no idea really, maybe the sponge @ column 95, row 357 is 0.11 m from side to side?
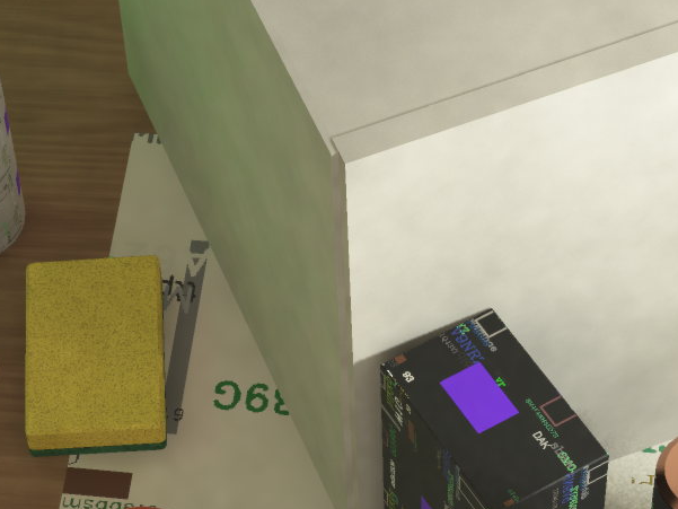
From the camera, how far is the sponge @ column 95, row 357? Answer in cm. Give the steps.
Actual size ≈ 7.5 cm
Edges: (26, 358), (164, 354)
Size in pixels = √((164 − 26)² + (358 − 354)²) = 138 px
Focal length ≈ 2850 px
Depth = focal length × actual size ÷ size in pixels = 2850 × 7.5 ÷ 138 = 154.9 cm
